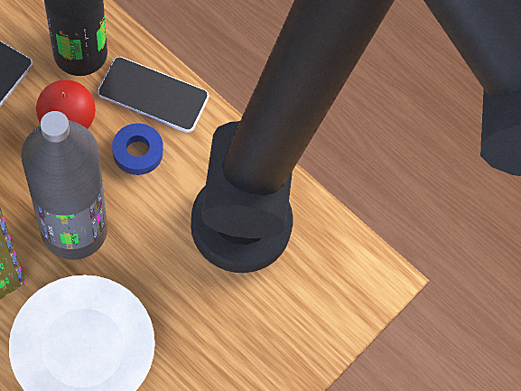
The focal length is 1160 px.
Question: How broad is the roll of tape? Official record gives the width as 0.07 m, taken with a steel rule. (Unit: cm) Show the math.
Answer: Real span = 7.0 cm (as stated)
Answer: 7.0 cm
